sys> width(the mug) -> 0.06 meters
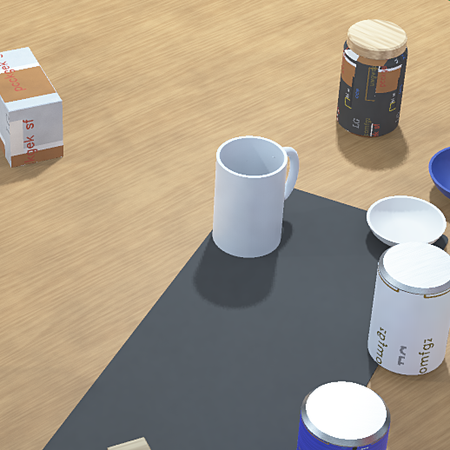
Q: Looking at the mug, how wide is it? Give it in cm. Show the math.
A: True span ≈ 6.0 cm (as stated)
Answer: 6.0 cm
